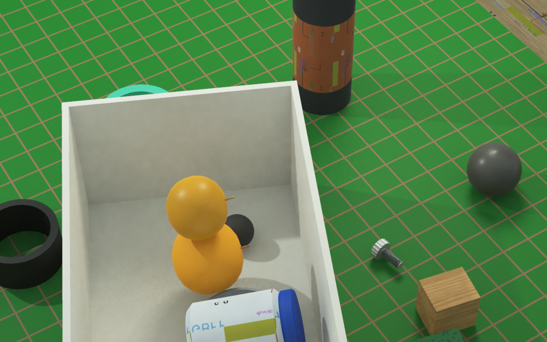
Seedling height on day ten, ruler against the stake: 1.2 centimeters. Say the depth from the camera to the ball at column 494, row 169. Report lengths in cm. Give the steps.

Real size ≈ 6.4 cm
Edges: (466, 169), (522, 169)
Size in the image = 522 − 466 = 56 px
Focal length ≈ 1190 px
Distance from the camera = focal length × real size ÷ size in the image = 1190 × 6.4 ÷ 56 = 136.0 cm
